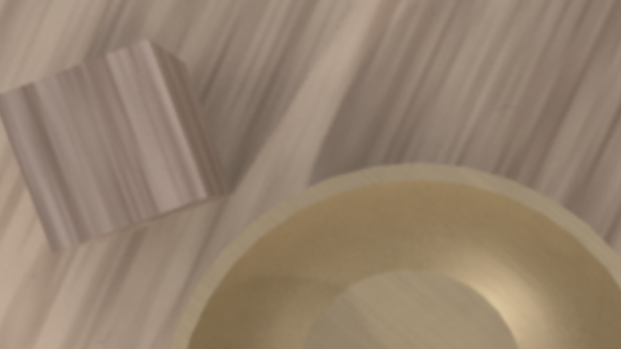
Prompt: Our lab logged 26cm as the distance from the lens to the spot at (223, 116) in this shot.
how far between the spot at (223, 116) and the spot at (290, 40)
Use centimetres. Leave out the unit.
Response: 3

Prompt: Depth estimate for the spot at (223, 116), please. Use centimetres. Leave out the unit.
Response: 26

